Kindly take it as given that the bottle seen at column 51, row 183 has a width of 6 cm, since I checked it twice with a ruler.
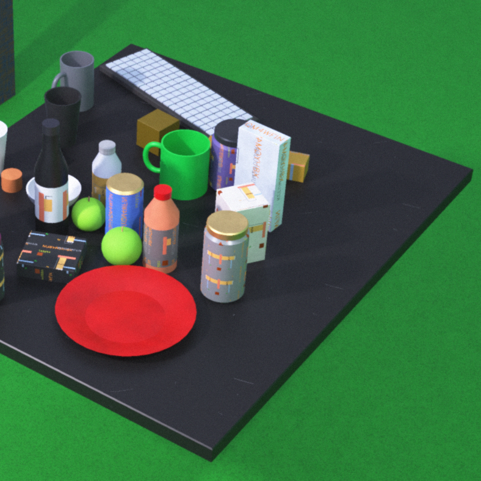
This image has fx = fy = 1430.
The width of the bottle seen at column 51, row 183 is 6 cm.
